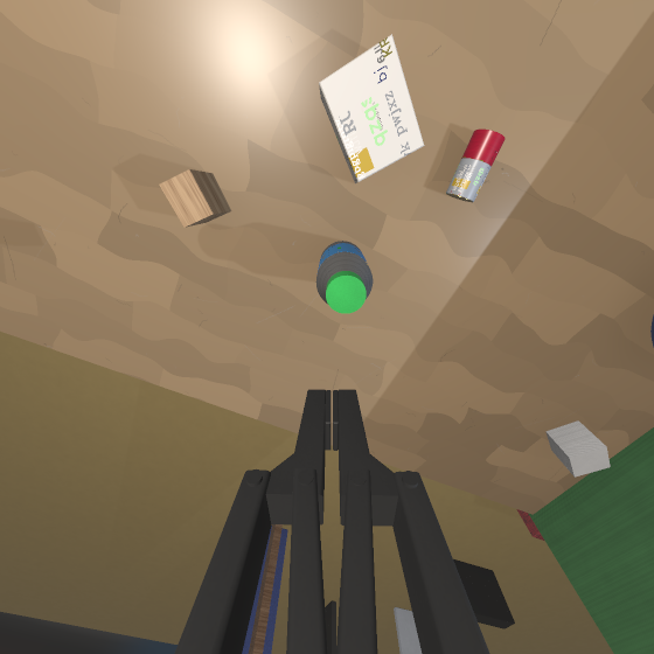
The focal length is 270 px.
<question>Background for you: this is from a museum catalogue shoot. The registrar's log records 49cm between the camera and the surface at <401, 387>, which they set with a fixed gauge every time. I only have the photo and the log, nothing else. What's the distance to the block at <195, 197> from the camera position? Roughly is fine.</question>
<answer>30cm</answer>
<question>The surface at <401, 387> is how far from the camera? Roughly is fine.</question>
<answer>49cm</answer>
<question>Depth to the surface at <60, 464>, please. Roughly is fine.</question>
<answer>219cm</answer>
